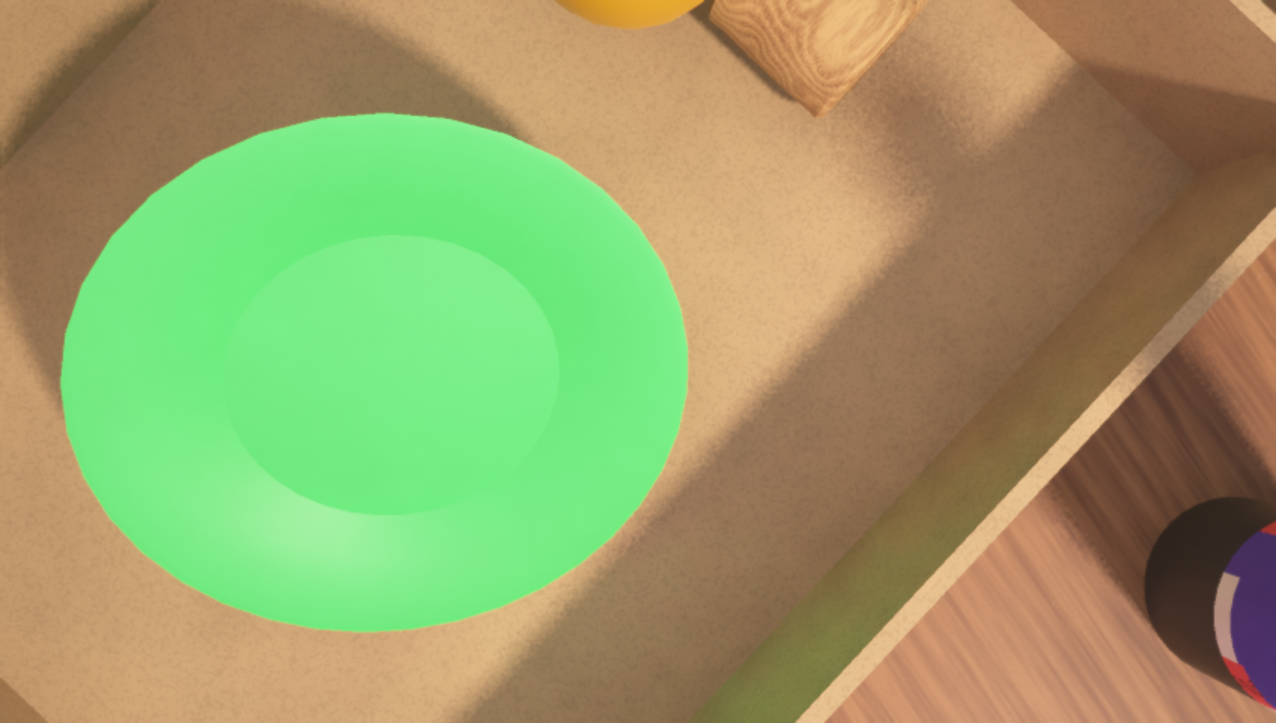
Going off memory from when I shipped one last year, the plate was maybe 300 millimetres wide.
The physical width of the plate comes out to 166 millimetres.
